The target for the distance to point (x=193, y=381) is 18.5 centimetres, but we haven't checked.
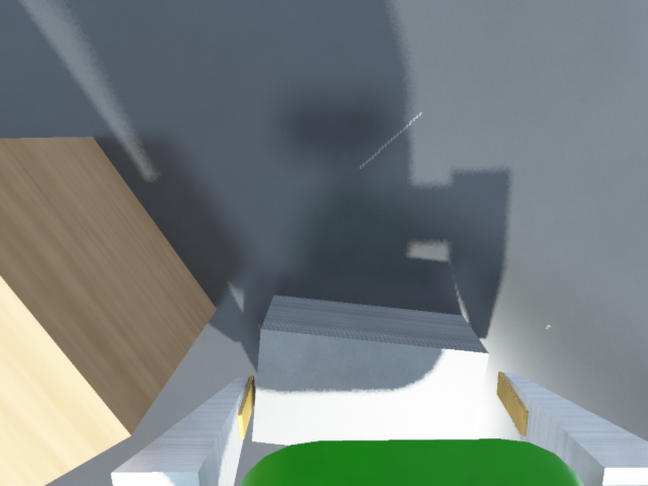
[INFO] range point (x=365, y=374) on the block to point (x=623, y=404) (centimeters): 9.2
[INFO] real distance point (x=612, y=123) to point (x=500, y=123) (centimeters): 3.1
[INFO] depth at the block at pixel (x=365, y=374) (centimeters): 11.9
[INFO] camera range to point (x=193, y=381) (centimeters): 14.9
